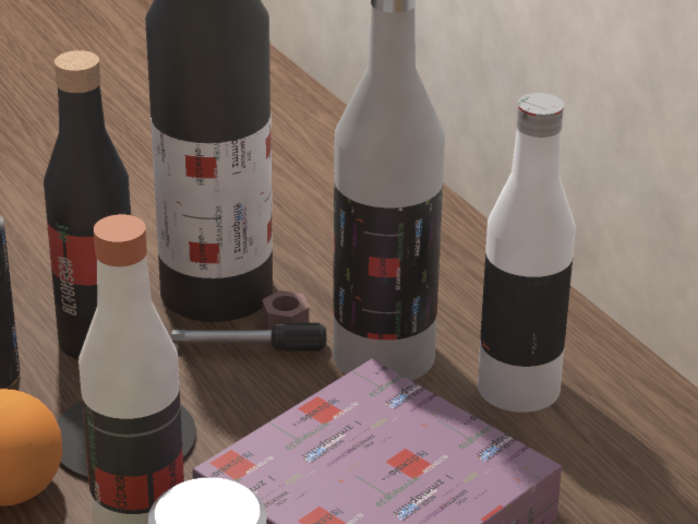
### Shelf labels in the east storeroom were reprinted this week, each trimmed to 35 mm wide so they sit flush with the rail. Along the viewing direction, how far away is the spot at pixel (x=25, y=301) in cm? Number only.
138.7

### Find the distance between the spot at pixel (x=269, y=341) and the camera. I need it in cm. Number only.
133.1

